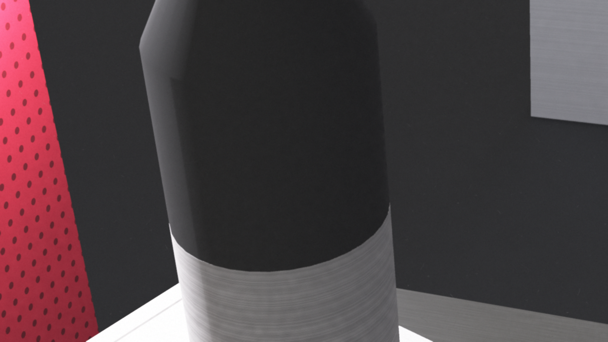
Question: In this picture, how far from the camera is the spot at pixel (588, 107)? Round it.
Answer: 336 cm

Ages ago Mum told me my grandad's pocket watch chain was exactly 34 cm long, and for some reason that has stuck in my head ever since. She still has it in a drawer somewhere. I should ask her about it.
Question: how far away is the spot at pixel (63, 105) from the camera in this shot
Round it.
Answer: 376 cm

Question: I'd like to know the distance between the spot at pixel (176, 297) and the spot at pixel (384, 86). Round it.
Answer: 294 cm

